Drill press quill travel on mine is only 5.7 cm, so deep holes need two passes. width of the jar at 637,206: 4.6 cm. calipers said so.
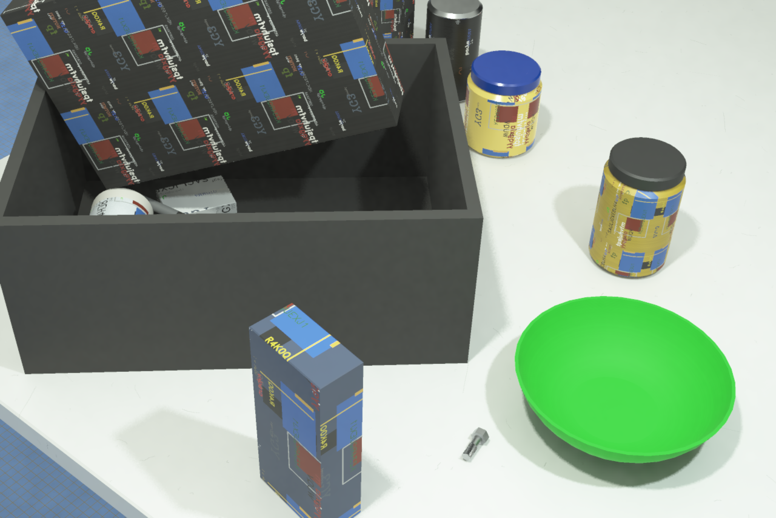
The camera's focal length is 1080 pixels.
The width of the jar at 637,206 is 4.6 cm.
